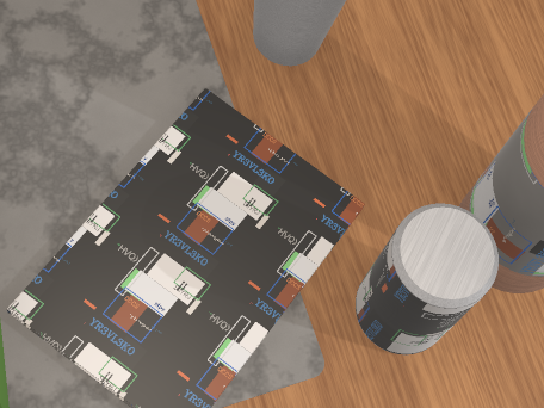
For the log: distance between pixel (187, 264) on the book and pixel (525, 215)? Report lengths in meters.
Roughly 0.227 metres
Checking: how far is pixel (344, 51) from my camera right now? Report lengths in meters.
Roughly 0.86 metres
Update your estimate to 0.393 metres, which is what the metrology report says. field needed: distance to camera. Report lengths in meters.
0.393 metres
